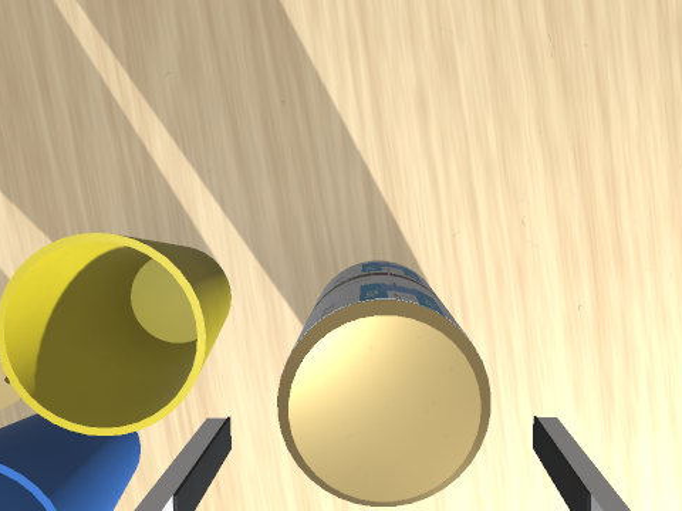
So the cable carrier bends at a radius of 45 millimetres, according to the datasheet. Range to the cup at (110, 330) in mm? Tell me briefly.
The camera is separated from the cup at (110, 330) by 267 millimetres.
